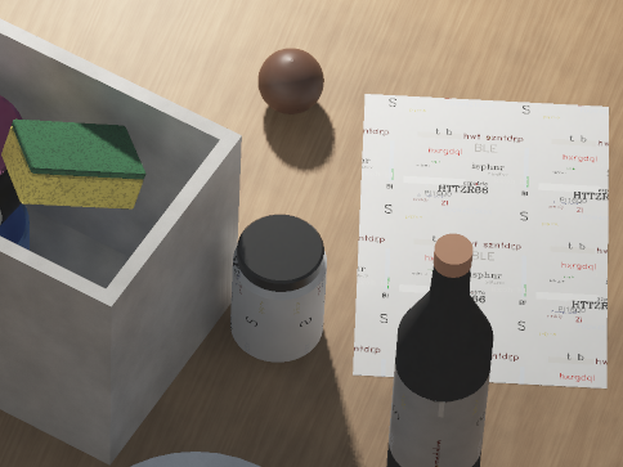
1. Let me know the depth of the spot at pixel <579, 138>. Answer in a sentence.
The camera sees the spot at pixel <579, 138> at a depth of 4.53 meters.
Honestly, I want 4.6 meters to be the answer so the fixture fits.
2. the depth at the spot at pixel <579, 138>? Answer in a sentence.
The z-distance from the camera to the spot at pixel <579, 138> is 4.53 meters.
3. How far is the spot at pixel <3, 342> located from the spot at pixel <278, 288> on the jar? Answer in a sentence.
The distance from the spot at pixel <278, 288> on the jar to the spot at pixel <3, 342> is 0.23 meters.
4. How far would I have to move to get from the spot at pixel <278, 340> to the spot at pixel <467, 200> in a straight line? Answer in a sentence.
The direct distance between the spot at pixel <278, 340> and the spot at pixel <467, 200> works out to 0.24 meters.
